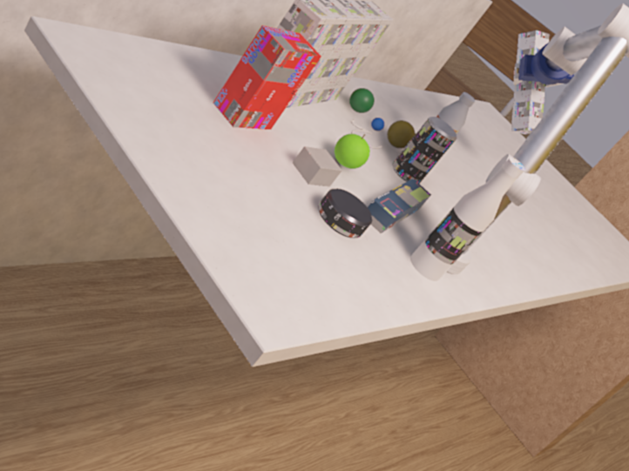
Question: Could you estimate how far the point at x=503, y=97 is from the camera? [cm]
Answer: 599 centimetres

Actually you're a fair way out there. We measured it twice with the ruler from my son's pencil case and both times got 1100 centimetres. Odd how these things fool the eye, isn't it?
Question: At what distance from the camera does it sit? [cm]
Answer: 1100 centimetres

